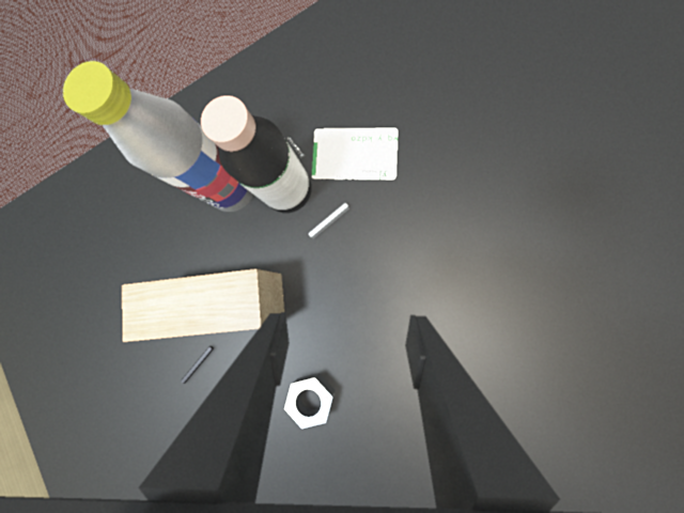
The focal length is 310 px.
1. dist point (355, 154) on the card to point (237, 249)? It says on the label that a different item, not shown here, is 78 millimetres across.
About 157 millimetres
